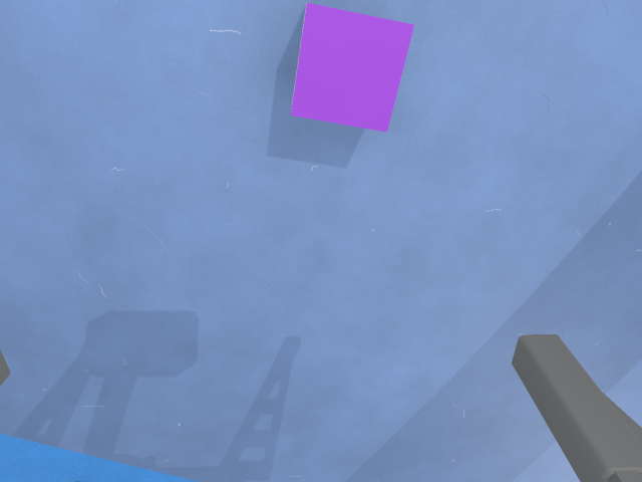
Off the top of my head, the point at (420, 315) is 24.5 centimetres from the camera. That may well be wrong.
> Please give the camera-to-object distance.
approx. 27.6 centimetres
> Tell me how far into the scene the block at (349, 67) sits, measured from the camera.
approx. 16.3 centimetres
